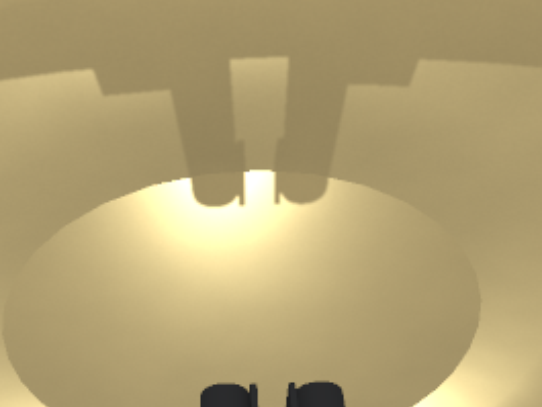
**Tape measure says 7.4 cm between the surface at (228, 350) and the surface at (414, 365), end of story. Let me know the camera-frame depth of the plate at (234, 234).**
17 cm

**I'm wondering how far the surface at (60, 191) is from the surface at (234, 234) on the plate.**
5.1 cm

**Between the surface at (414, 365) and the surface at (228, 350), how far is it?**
7.4 cm

